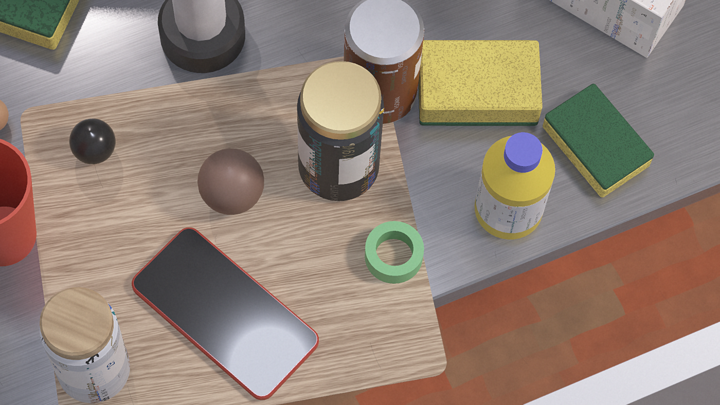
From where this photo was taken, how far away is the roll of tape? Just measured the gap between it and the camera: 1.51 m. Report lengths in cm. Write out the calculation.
Depth: about 151.0 cm, as given
There's nothing to calculate: the depth is 151.0 cm.
